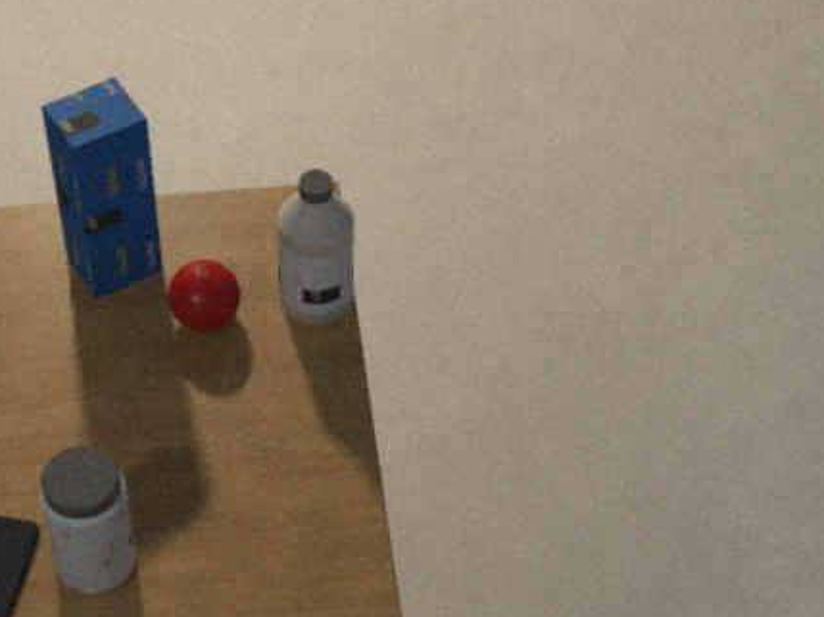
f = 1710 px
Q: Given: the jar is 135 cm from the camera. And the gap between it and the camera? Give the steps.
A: Distance from the camera = 135.0 cm (from the question)
So the depth is 135.0 cm.
